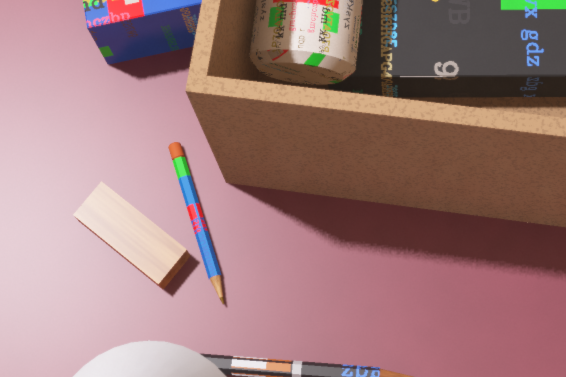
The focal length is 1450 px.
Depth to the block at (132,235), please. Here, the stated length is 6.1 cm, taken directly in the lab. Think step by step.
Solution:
Physical span ≈ 6.1 cm (given)
Edges: (87, 198), (177, 271)
Span in pixels = √((177 - 87)² + (271 - 198)²) = 116 px
Depth = focal length × physical span / span in pixels = 1450 × 6.1 / 116 = 76.2 cm
